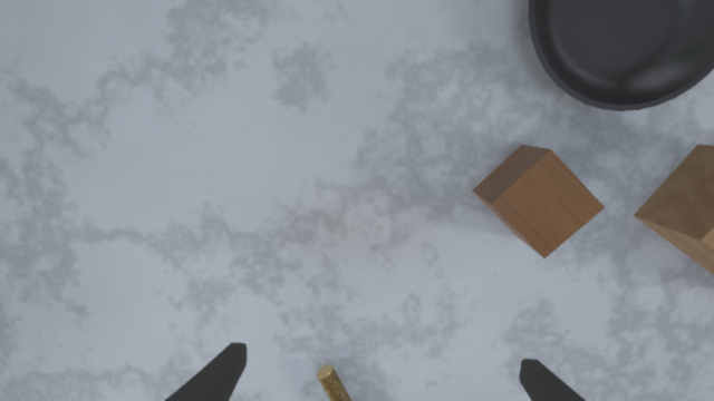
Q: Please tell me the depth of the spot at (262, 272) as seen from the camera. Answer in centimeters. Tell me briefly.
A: In camera coordinates, the spot at (262, 272) has a depth of 23.2 cm.
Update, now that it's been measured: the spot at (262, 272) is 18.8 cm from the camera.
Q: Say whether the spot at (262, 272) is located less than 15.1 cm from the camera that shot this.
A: No.
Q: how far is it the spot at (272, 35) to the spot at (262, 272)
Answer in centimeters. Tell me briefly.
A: A string stretched from the spot at (272, 35) to the spot at (262, 272) would measure 11.3 cm.
